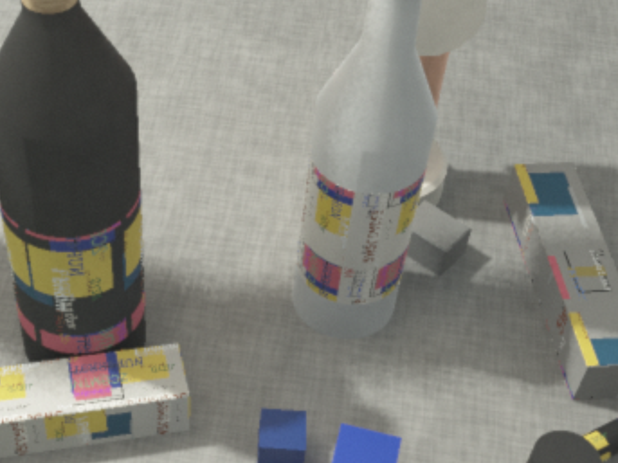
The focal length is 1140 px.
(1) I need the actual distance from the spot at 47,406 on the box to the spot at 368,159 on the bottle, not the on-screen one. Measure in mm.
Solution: 256 mm
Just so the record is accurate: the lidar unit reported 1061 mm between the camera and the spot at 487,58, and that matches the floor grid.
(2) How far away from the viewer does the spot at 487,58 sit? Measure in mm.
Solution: 1061 mm
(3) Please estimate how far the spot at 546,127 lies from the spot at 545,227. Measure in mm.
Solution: 167 mm
